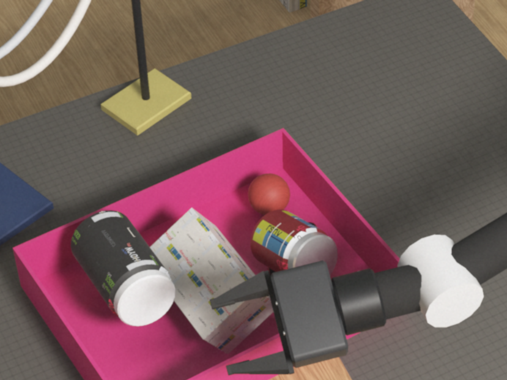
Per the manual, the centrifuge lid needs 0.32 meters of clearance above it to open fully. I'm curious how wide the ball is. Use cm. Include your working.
Depth ≈ 203.1 cm
Edges: (248, 198), (288, 187)
Apparent size = √((288 − 248)² + (198 − 187)²) = 41 px
Focal length ≈ 1530 px
Physical size = depth × apparent size / focal length = 203.1 × 41 / 1530 = 5.4 cm
